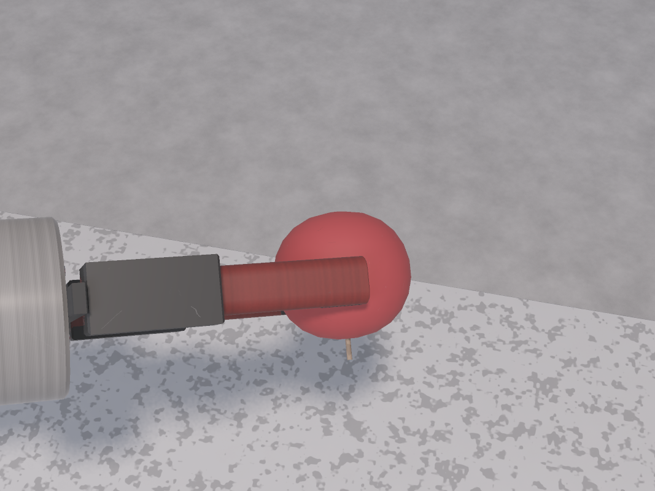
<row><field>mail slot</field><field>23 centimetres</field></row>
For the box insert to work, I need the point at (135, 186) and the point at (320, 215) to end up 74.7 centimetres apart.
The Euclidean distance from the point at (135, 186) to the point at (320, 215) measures 133.7 centimetres.
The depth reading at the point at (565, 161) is 185.4 centimetres.
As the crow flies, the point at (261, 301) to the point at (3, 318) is 10.6 centimetres.
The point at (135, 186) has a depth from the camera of 180.1 centimetres.
